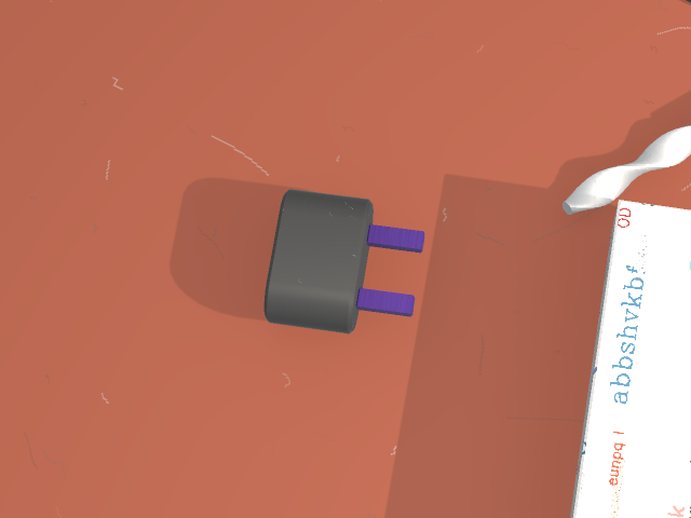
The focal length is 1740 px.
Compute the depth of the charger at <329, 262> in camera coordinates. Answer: The range from the camera to the charger at <329, 262> is 22 in.
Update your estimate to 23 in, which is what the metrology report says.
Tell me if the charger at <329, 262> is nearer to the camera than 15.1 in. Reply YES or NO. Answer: NO
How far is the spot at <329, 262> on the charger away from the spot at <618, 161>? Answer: The vector from the spot at <329, 262> on the charger to the spot at <618, 161> has a length of 4.4 in.
